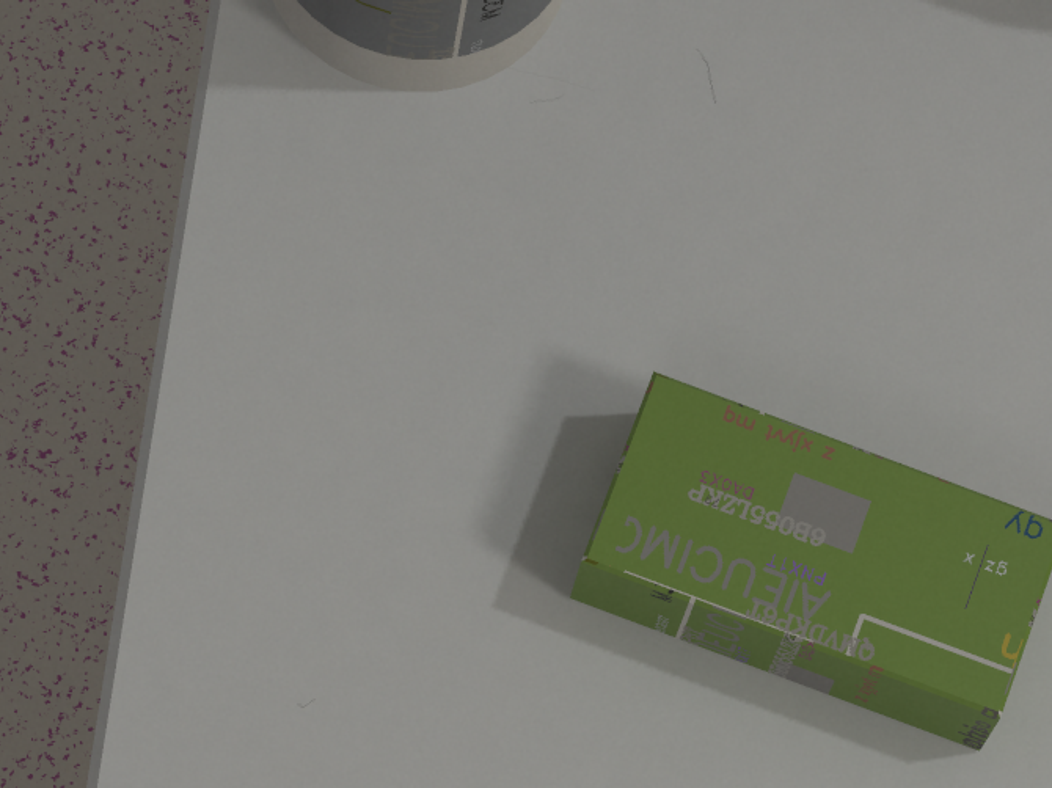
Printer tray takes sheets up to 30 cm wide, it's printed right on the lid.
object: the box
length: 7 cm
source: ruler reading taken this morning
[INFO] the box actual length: 7 cm.
